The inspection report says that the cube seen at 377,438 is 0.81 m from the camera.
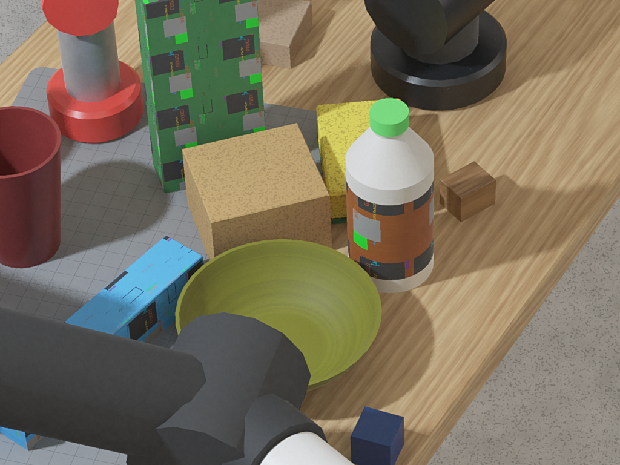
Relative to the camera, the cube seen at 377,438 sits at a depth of 0.81 m.
